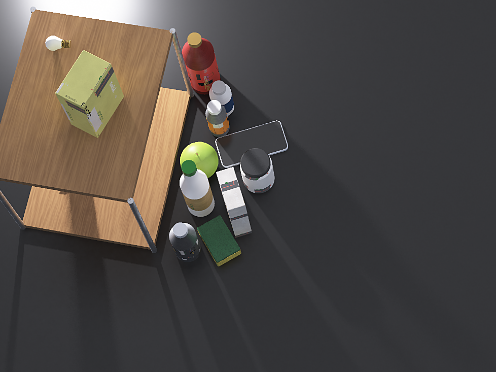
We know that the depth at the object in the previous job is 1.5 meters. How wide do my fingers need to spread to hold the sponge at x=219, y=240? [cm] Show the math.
Distance from the camera ~ 303.0 cm
Opposite edges: (207, 247), (231, 233)
Size in pixels = sqrt((231 - 207)**2 + (247 - 233)**2) = 28 px
Focal length ~ 1420 px
Actual size = distance from the camera * size in pixels / focal length = 303.0 * 28 / 1420 = 6.0 cm
